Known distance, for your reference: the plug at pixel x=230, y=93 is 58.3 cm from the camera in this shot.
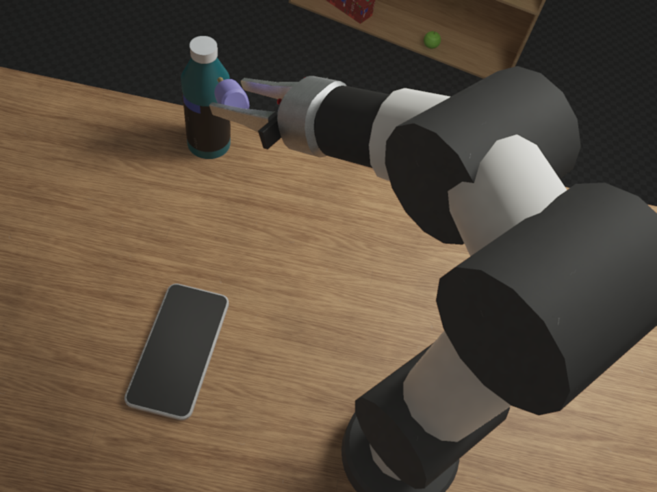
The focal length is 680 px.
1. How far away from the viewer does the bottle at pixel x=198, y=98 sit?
79 cm
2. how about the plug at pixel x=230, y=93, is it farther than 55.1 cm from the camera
Yes
